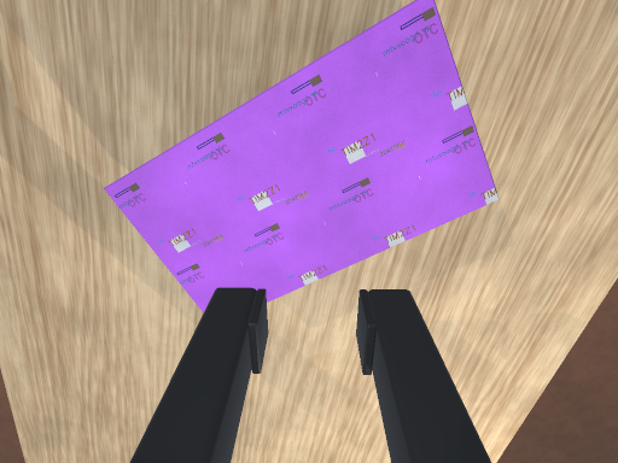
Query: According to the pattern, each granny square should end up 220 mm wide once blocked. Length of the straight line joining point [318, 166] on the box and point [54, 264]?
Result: 298 mm
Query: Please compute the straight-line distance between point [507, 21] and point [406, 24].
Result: 134 mm
